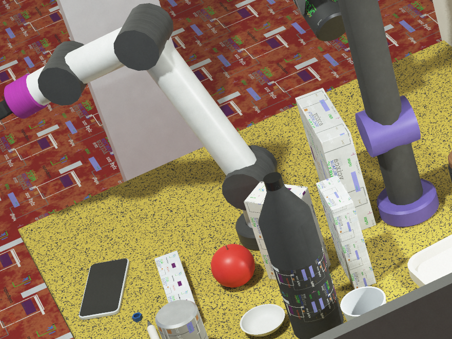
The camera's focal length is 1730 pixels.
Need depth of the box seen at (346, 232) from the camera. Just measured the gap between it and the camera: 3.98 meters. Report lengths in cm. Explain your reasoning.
Depth ≈ 398.0 cm (your figure)
There's nothing to calculate: the depth is 398.0 cm.
